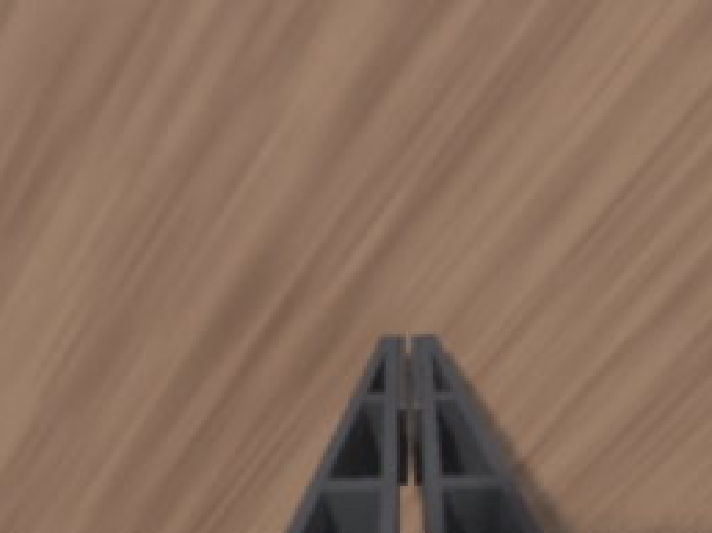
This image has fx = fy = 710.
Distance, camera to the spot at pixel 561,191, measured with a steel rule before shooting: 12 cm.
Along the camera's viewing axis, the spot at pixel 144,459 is 14 cm out.
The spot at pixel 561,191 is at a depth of 12 cm.
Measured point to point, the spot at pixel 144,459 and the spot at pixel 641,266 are 10 cm apart.
